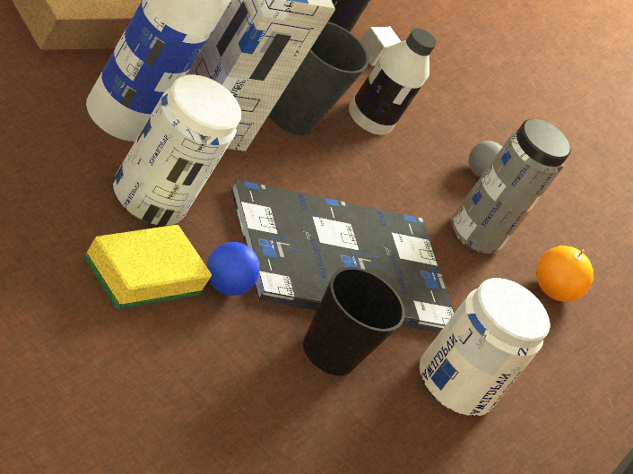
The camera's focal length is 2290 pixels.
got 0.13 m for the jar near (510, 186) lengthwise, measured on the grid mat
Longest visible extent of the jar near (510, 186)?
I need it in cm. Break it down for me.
Physical size = 13.0 cm, as given
There's nothing to calculate: the length is 13.0 cm.
